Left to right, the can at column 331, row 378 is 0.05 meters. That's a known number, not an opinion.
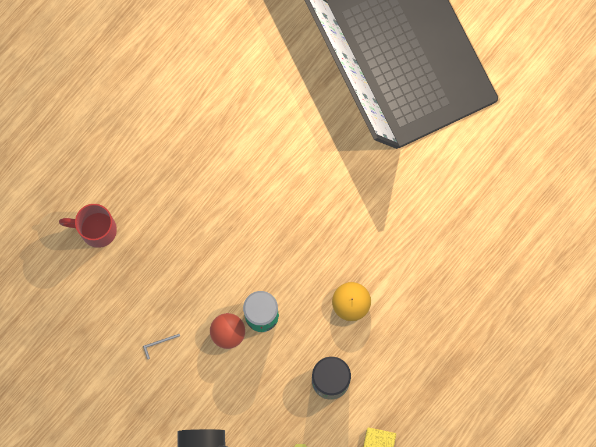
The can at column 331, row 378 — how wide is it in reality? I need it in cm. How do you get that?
Real span = 5.0 cm (from the question)
Answer: 5.0 cm
